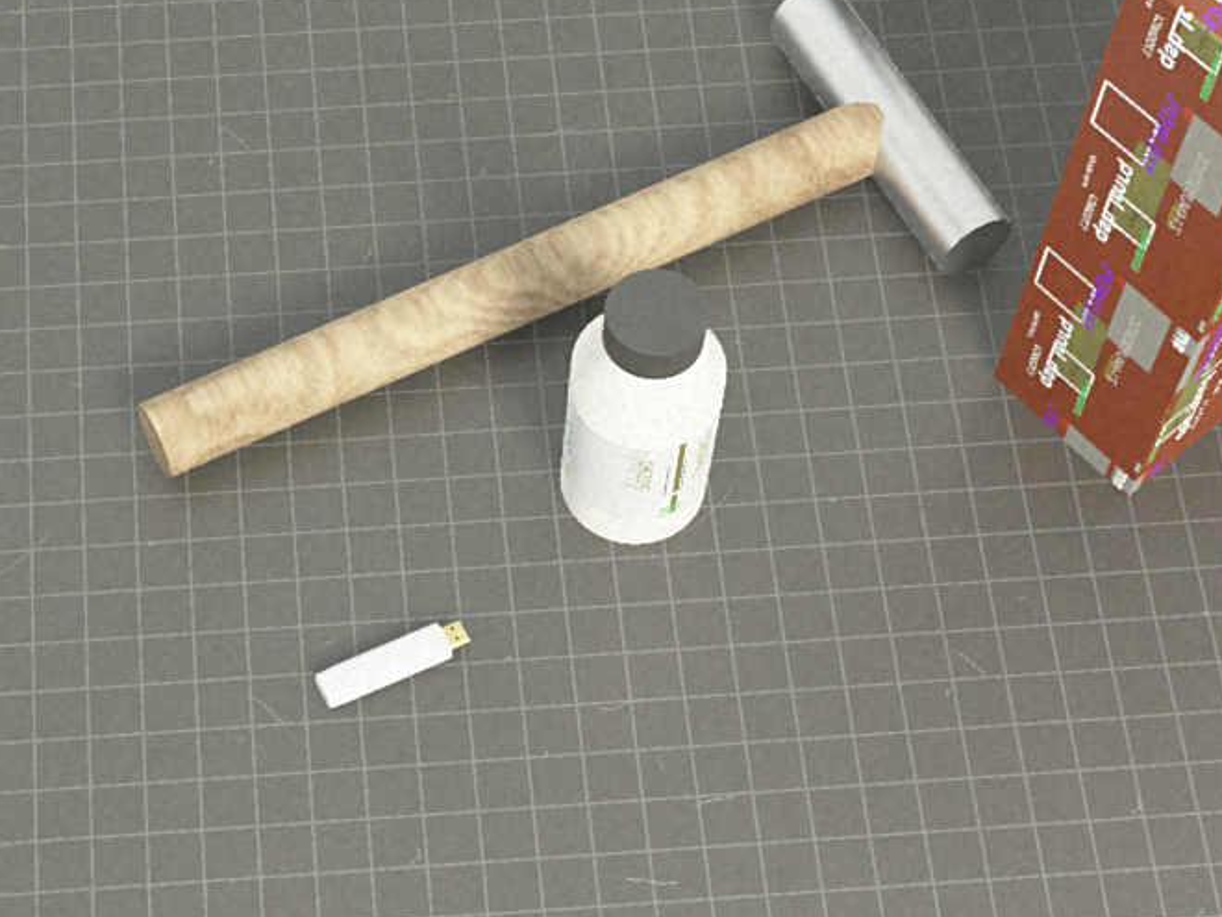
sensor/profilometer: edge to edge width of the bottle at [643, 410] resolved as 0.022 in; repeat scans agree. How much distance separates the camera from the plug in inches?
About 33.8 in.
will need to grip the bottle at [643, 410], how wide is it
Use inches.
It looks closer to 1.7 in, so I'd double-check that 0.022 in.
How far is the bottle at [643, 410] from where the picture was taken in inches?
About 32.3 in.
